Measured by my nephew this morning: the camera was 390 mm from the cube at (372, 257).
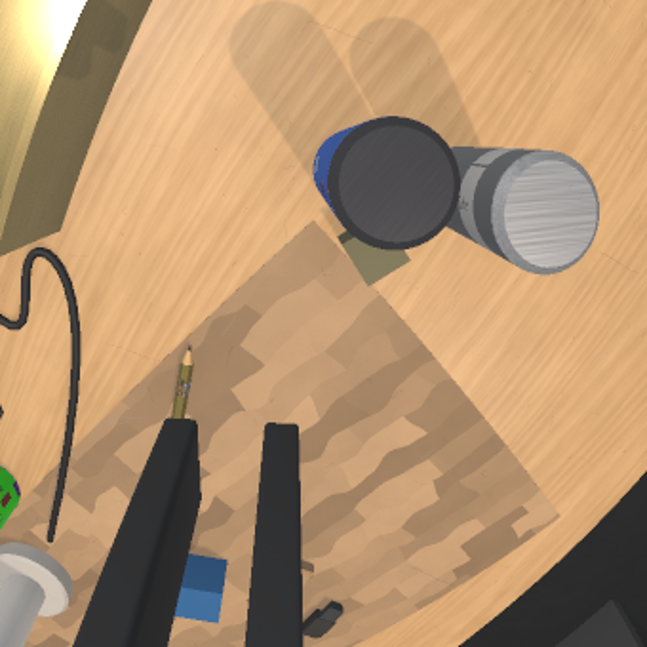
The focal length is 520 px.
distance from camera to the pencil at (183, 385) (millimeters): 445
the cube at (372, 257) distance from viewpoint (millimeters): 390
